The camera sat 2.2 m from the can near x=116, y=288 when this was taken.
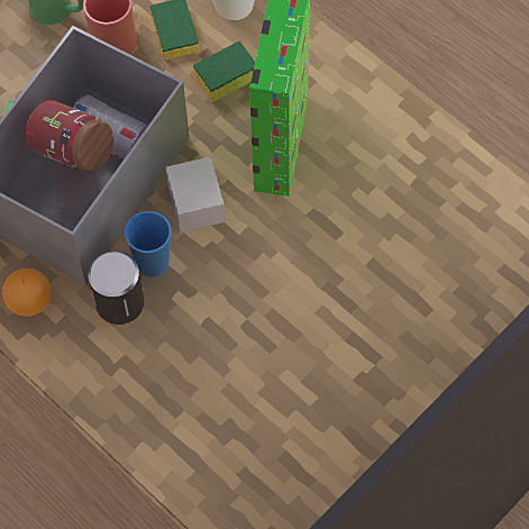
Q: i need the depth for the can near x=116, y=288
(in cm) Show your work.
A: Depth ~ 220.0 cm (from the question)
Answer: 220.0 cm
